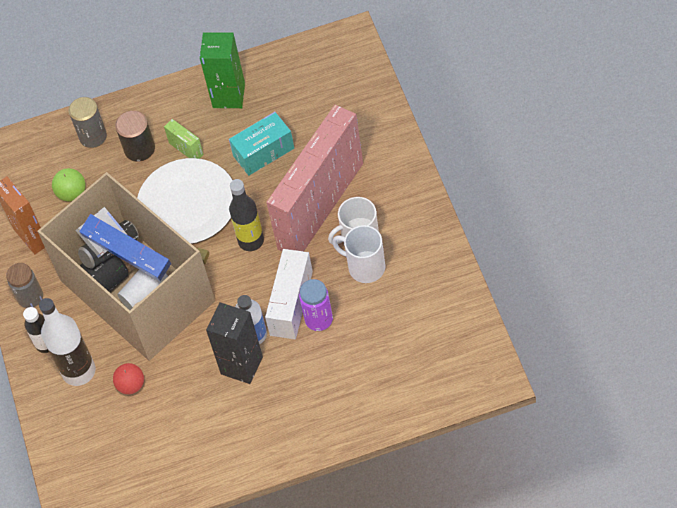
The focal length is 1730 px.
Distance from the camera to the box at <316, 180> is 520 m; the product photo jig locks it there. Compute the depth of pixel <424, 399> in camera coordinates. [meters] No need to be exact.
roughly 3.7 m

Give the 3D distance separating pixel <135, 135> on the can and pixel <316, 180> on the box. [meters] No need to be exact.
roughly 0.5 m

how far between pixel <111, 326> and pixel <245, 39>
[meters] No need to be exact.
roughly 1.5 m

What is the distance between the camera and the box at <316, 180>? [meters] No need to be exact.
520 m can't be right. It looks like about 3.8 m.

